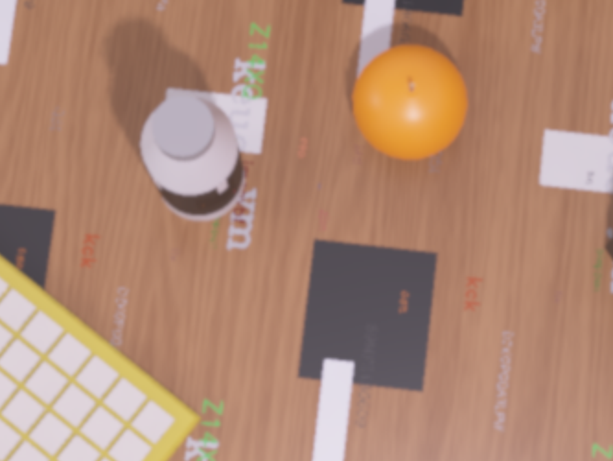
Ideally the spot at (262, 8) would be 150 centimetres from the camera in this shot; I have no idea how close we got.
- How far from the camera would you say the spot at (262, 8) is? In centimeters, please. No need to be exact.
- approx. 111 centimetres
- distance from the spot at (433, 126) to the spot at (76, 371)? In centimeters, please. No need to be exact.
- approx. 23 centimetres
